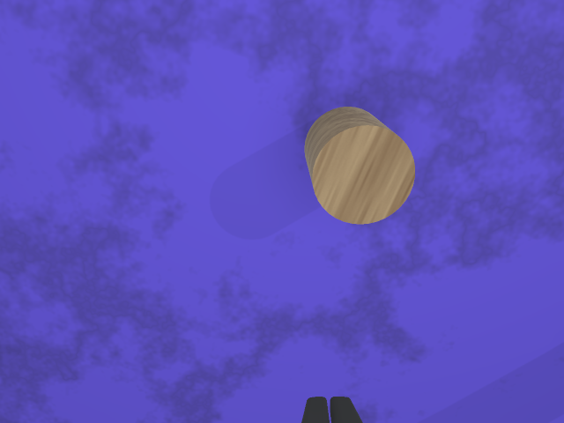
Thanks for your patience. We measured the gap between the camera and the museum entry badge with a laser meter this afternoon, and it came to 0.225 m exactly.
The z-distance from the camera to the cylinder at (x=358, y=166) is 0.224 m.
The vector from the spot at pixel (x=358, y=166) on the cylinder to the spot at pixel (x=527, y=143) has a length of 0.134 m.
